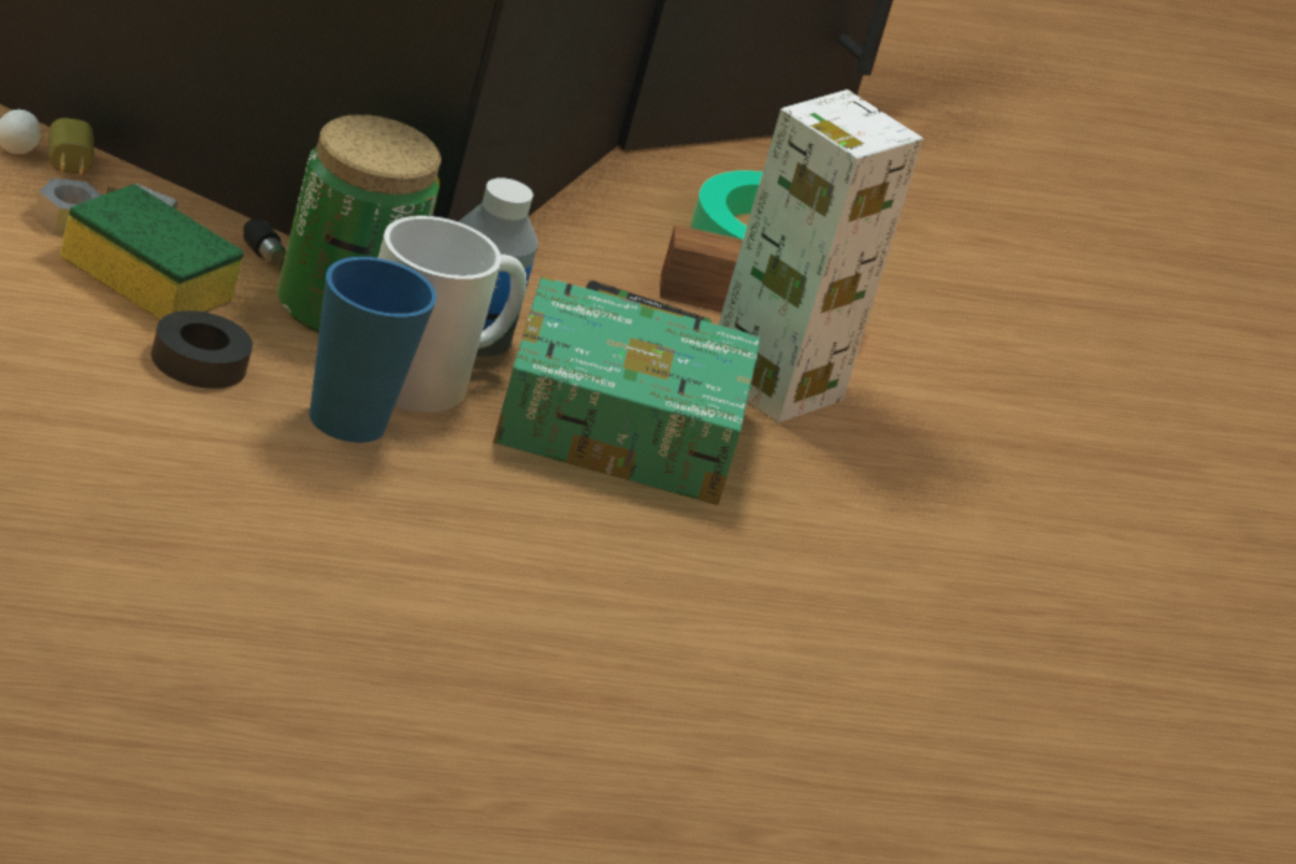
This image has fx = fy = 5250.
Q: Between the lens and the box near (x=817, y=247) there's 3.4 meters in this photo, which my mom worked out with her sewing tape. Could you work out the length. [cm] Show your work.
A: Depth ≈ 340.0 cm (given)
Edges: (764, 412), (860, 98)
Apparent size = √((860 − 764)² + (412 − 98)²) = 328 px
Actual size = depth × apparent size ÷ focal length = 340.0 × 328 ÷ 5250 = 21.2 cm
